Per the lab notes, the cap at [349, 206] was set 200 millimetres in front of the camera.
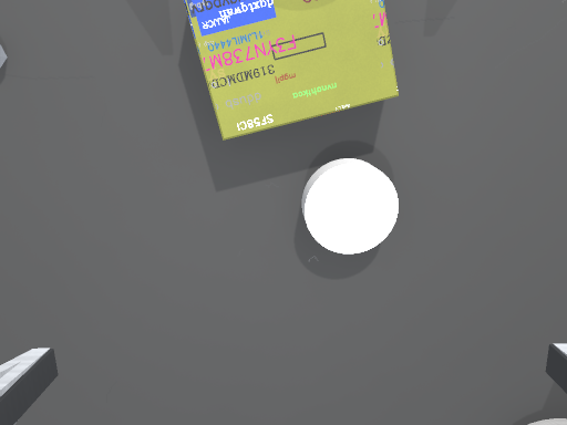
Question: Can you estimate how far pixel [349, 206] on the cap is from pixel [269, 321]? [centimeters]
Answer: 8 cm.

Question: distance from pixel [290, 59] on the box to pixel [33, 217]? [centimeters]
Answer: 14.6 cm.

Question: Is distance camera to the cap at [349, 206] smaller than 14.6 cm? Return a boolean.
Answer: False

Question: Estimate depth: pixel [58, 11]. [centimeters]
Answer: 18.3 cm.

